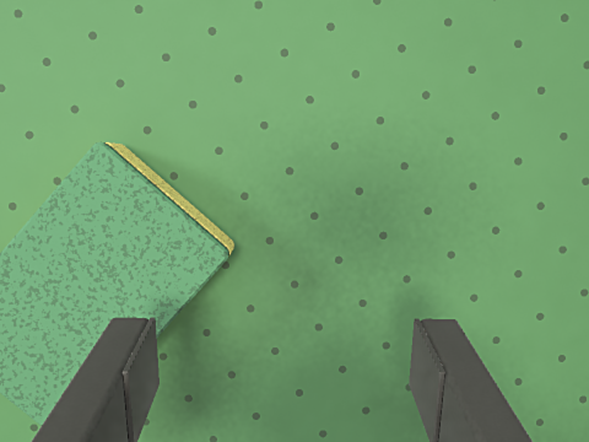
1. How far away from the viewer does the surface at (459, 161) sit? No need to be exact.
0.23 m
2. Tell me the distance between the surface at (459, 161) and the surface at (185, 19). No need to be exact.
0.12 m
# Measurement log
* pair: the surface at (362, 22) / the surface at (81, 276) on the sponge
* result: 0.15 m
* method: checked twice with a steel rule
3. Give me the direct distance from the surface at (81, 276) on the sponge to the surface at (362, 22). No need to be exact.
0.15 m
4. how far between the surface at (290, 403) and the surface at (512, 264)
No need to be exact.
0.11 m
